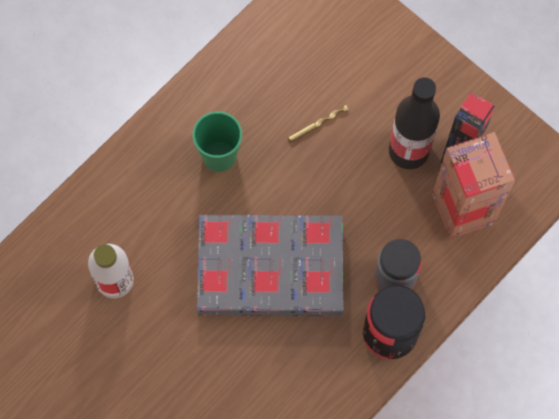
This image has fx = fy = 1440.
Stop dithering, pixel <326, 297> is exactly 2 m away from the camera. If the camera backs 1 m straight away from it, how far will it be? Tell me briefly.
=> That comes to 3 m.
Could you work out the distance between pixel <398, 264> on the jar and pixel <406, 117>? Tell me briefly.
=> 0.2 m
